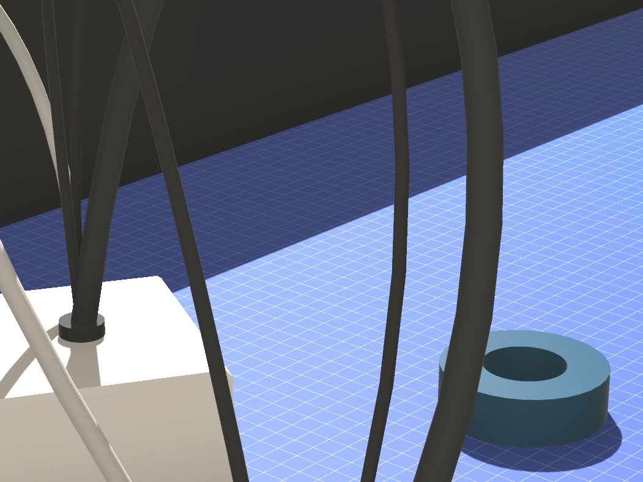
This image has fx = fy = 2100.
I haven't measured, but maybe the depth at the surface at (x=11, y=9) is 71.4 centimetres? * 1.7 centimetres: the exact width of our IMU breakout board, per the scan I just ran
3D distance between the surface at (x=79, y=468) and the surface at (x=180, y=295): 21.7 centimetres
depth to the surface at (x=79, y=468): 68.7 centimetres
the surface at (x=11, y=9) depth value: 97.6 centimetres
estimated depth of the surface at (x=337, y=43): 116.8 centimetres
